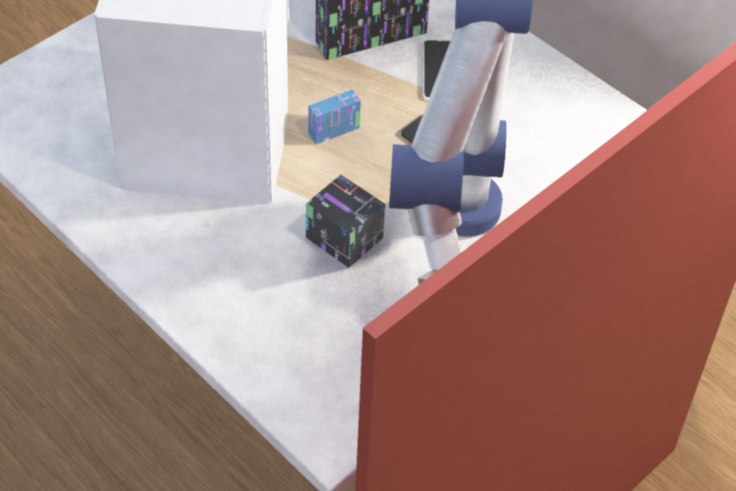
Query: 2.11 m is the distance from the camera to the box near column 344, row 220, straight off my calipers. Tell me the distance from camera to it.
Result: 2.11 m
